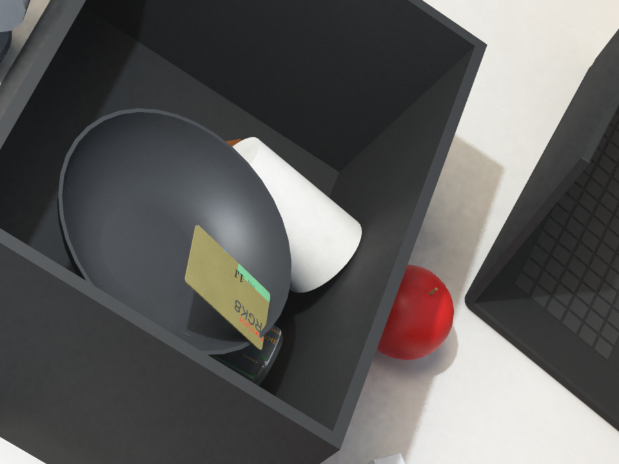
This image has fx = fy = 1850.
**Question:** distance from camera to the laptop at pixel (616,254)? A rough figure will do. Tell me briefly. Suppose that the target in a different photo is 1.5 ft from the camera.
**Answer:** Maybe 6 ft.

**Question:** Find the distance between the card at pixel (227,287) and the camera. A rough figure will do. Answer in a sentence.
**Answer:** The card at pixel (227,287) sits about 4 ft away.

